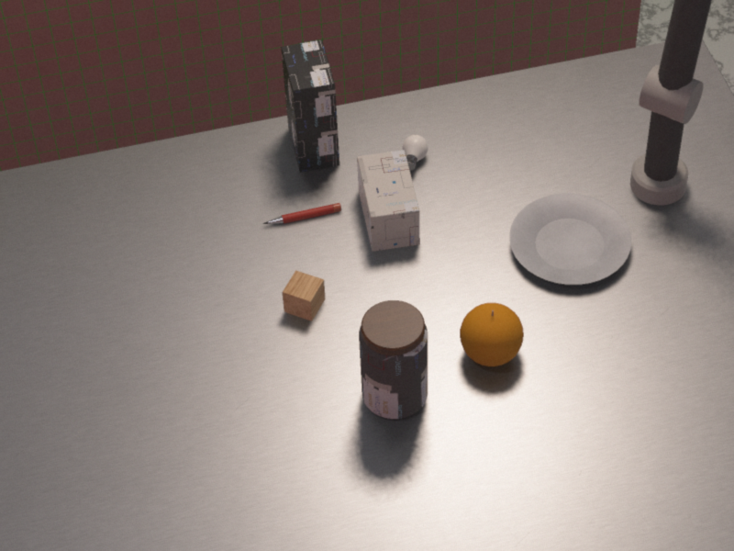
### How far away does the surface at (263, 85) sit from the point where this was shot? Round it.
2.9 m

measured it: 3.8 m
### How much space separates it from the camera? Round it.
3.8 m

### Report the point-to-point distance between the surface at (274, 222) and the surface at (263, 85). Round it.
0.7 m

